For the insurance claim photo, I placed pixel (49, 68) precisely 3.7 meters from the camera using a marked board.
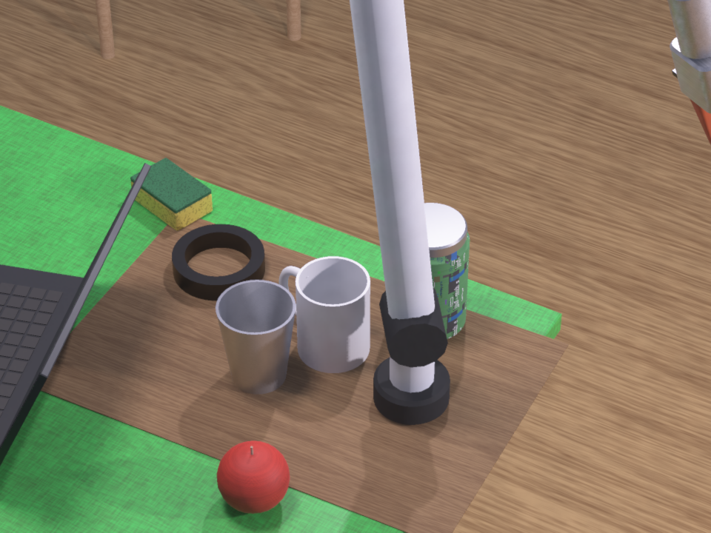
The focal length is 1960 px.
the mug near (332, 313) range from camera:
1.9 meters
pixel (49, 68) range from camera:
3.7 meters
